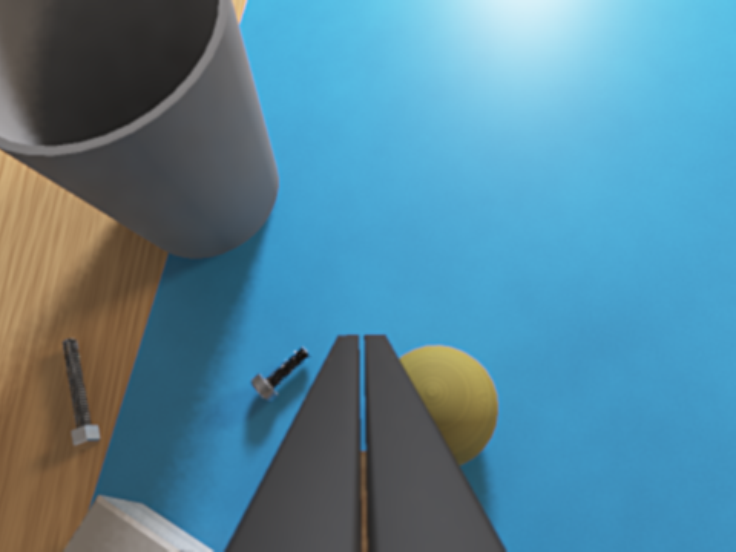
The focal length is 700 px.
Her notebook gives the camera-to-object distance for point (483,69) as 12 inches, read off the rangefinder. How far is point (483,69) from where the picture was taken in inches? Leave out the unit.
12

